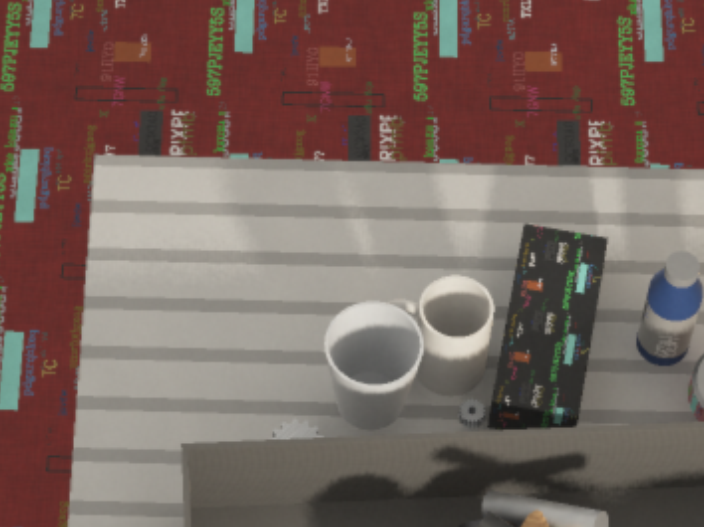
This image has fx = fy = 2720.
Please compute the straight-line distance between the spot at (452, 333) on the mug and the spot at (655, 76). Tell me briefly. roughly 4.4 feet
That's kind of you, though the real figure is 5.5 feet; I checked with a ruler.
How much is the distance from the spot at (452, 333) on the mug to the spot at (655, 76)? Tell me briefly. 5.5 feet
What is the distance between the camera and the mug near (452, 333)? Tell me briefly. 10.4 feet.
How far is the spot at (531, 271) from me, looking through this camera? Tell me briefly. The depth is 10.3 feet.
